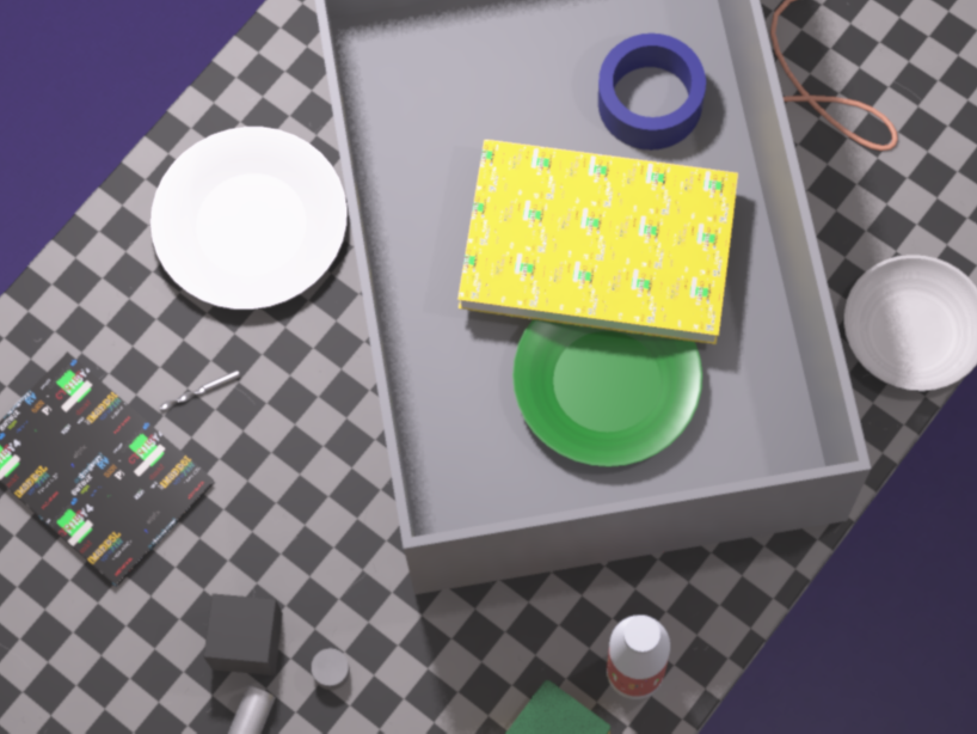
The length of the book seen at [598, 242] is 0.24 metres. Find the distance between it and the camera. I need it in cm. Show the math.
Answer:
Actual size = 24.0 cm (given)
Edges: (470, 224), (726, 258)
Apparent size = √((726 - 470)² + (258 - 224)²) = 258 px
Focal length ≈ 2300 px
Depth = focal length · actual size / apparent size = 2300 · 24.0 / 258 = 214.0 cm
